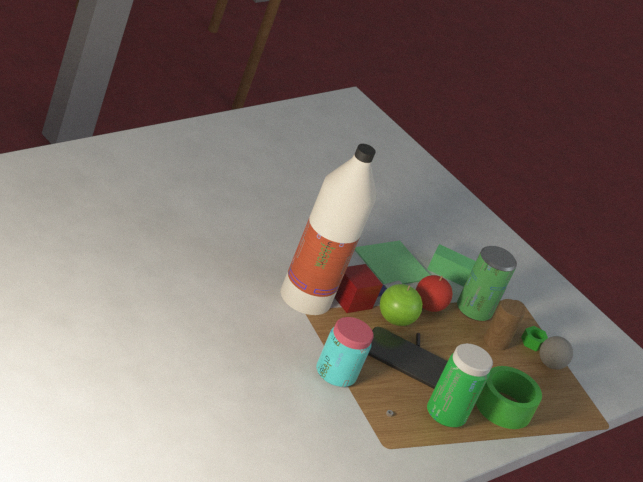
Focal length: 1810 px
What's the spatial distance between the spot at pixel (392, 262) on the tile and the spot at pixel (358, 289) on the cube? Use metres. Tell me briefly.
About 0.2 metres.
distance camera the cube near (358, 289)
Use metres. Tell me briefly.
2.98 metres.
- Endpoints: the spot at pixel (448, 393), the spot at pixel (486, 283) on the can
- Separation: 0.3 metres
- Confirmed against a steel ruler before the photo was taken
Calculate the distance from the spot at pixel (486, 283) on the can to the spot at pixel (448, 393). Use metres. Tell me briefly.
0.3 metres
